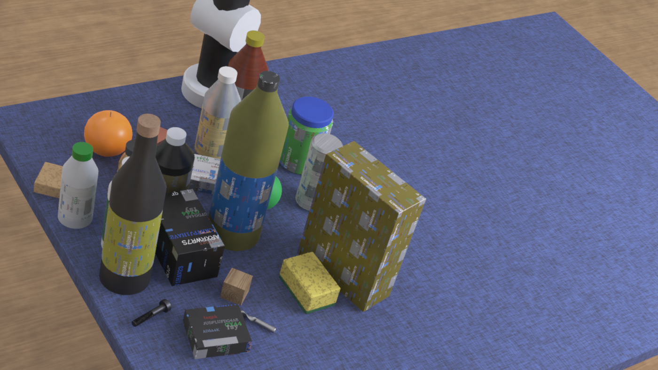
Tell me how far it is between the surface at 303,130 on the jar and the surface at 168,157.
~0.26 m
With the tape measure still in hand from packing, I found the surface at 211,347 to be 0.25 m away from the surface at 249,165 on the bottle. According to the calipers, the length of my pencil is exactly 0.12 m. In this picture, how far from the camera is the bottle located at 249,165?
~1.53 m
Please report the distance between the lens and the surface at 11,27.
~2.84 m
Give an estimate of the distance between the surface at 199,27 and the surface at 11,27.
~1.2 m
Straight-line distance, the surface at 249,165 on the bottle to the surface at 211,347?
0.25 m
